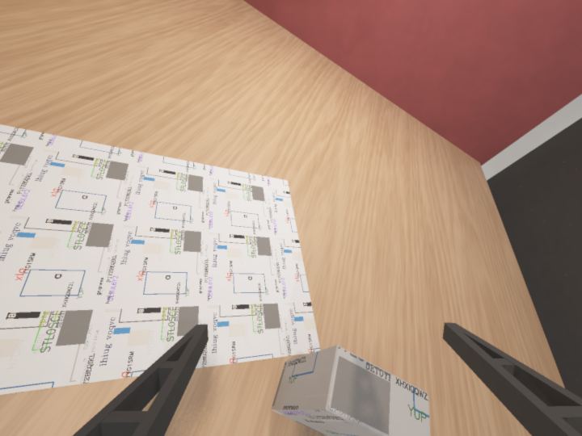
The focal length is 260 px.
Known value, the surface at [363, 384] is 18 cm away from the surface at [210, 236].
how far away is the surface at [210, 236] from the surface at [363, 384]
18 cm

